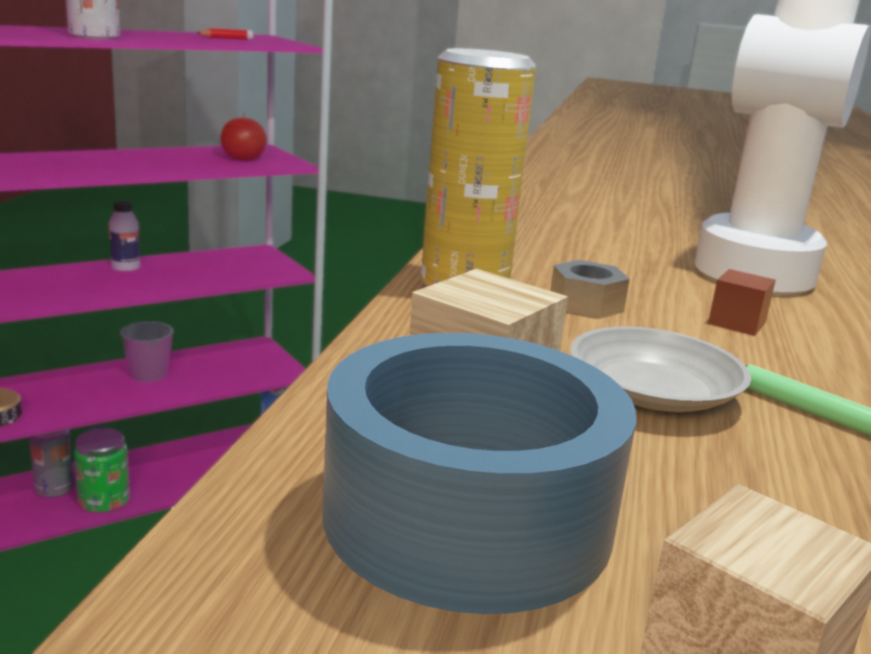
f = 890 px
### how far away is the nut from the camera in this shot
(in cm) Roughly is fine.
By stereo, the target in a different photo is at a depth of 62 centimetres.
50

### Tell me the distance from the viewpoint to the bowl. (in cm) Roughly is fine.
43

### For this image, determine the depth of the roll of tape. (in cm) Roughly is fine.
25

